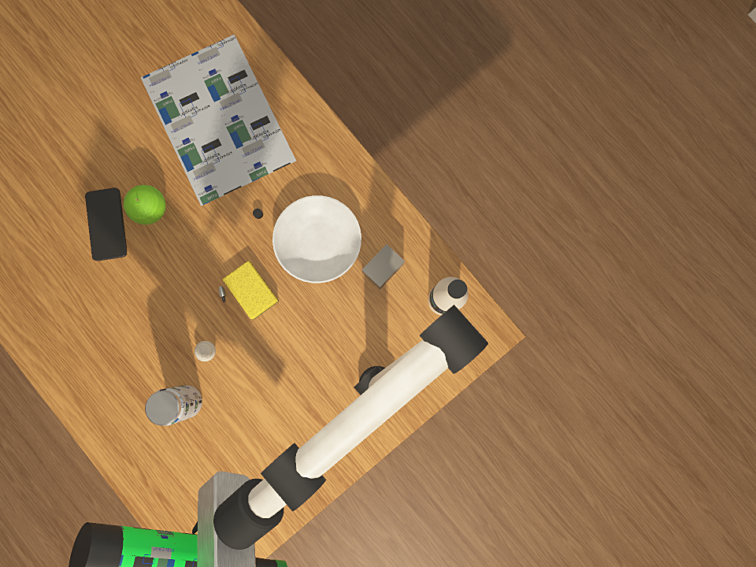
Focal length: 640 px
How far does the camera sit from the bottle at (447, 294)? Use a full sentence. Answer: Along the camera's viewing axis, the bottle at (447, 294) is 1065 millimeters out.
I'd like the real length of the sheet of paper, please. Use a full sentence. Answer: The longest visible dimension of the sheet of paper is 295 millimeters.
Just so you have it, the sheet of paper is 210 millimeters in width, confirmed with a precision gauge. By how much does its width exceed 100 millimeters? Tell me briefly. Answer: Going by the figure you gave, it's 110 millimeters.
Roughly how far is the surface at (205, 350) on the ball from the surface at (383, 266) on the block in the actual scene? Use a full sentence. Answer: In the real scene, the surface at (205, 350) on the ball and the surface at (383, 266) on the block are separated by 372 millimeters, point to point.
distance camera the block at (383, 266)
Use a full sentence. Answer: The camera sees the block at (383, 266) at a depth of 1221 millimeters.
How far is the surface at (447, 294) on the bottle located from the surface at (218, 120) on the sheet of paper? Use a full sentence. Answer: The vector from the surface at (447, 294) on the bottle to the surface at (218, 120) on the sheet of paper has a length of 610 millimeters.
